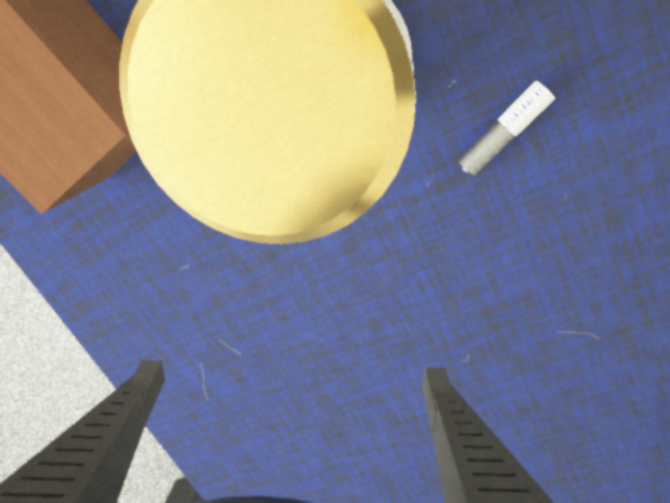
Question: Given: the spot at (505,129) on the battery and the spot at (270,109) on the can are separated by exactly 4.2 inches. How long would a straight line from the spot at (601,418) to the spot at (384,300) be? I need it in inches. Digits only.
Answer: 4.3

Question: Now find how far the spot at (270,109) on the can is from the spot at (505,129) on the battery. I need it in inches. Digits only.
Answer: 4.2

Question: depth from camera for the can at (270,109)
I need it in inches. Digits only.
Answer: 3.4

